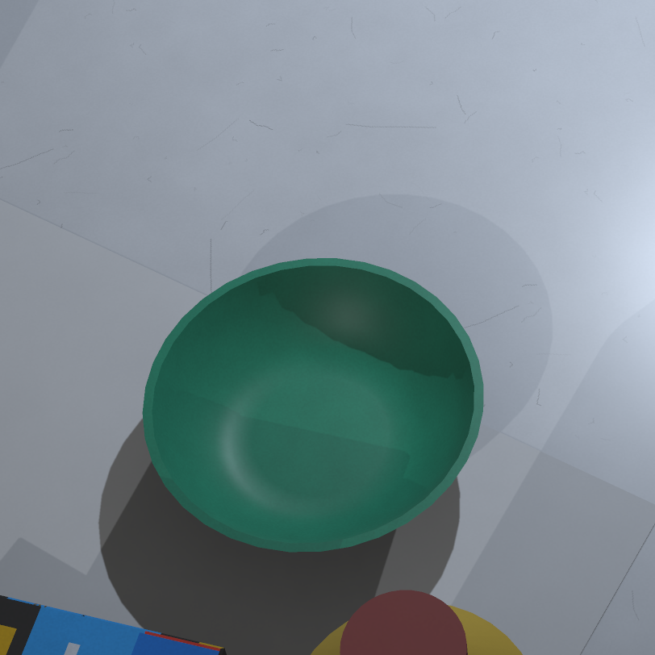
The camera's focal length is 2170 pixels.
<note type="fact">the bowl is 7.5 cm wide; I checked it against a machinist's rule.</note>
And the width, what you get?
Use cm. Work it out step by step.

Physical size = 7.5 cm (your figure)
So the width is 7.5 cm.
